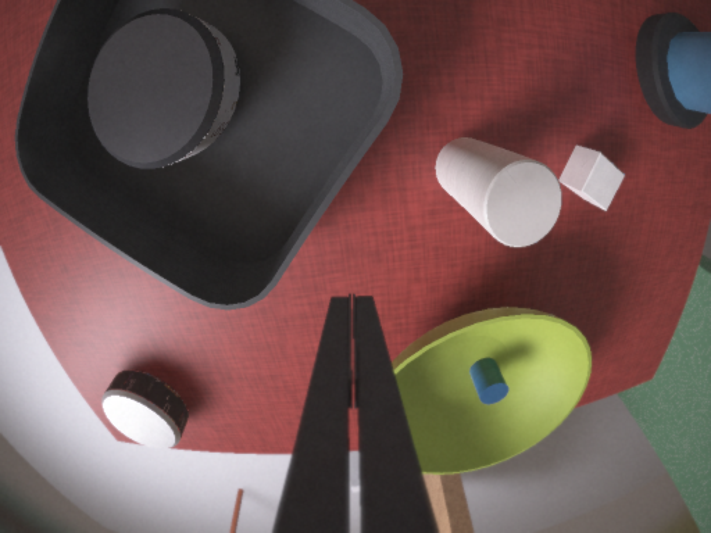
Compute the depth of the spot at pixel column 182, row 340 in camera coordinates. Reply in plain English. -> The distance from the camera to the spot at pixel column 182, row 340 is 244mm.
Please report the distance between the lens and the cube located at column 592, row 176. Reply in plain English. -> In camera coordinates, the cube located at column 592, row 176 has a depth of 164mm.
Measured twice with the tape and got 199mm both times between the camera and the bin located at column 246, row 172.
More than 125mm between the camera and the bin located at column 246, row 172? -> yes
